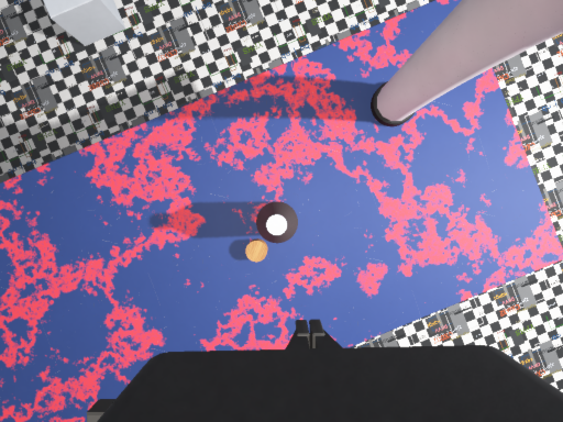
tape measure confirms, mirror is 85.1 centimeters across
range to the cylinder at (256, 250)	56.5 centimeters
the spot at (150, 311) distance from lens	59.8 centimeters
